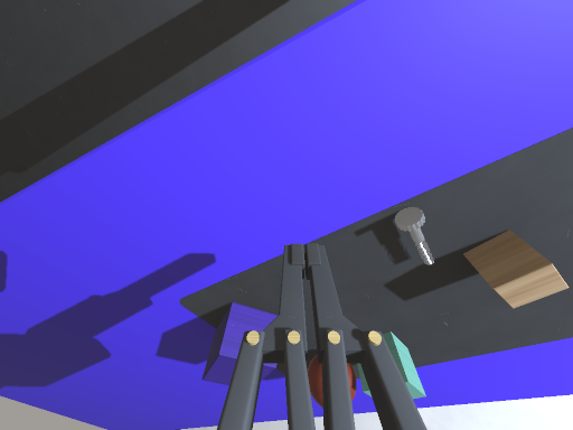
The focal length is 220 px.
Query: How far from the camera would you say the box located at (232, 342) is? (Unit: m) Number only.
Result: 0.215
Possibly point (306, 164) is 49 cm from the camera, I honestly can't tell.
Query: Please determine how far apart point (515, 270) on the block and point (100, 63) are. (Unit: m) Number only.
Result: 1.168
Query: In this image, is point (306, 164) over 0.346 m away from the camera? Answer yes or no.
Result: no
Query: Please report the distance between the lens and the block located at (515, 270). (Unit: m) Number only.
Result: 0.161
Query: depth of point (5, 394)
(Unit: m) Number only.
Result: 0.459
